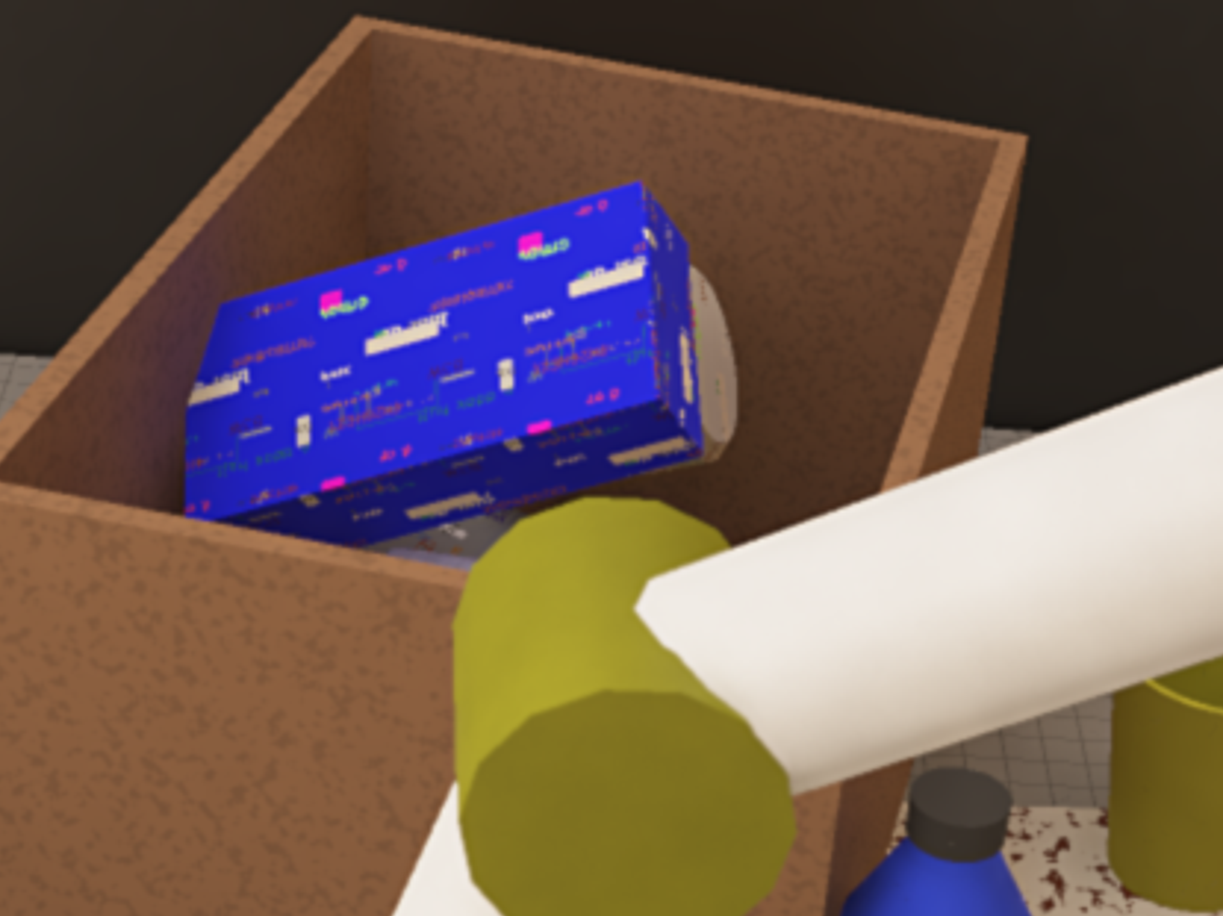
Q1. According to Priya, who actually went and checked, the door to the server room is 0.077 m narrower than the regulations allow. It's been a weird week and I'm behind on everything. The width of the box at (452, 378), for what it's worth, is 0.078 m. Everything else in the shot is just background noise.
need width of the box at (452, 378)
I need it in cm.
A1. 7.8 centimeters wide.

